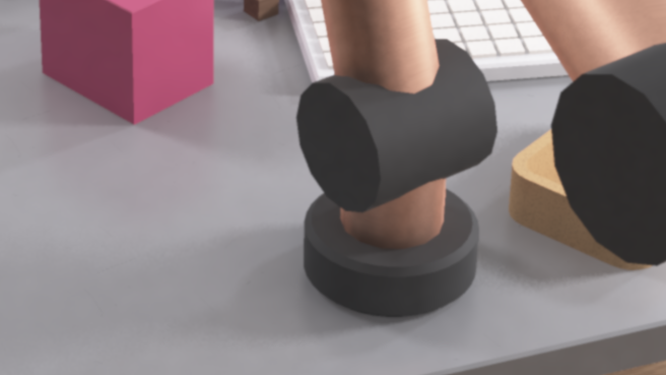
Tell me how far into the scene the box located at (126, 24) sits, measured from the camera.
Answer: 151 centimetres
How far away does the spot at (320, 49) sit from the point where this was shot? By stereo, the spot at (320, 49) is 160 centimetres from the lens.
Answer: 160 centimetres
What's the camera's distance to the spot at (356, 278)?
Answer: 137 centimetres
